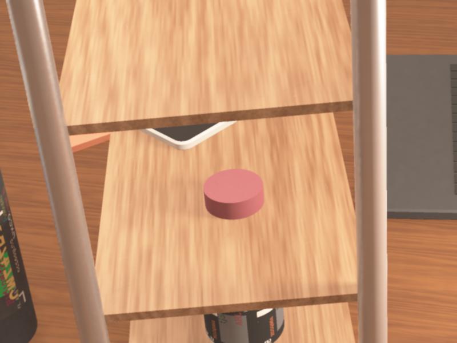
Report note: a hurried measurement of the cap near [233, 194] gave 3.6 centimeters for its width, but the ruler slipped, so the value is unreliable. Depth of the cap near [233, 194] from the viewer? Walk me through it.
Actual span ≈ 4.4 cm
Opposite edges: (204, 196), (263, 191)
Span in pixels = √((263 − 204)² + (196 − 191)²) = 59 px
Focal length ≈ 1080 px
Depth = focal length × actual span / span in pixels = 1080 × 4.4 / 59 = 80.5 cm
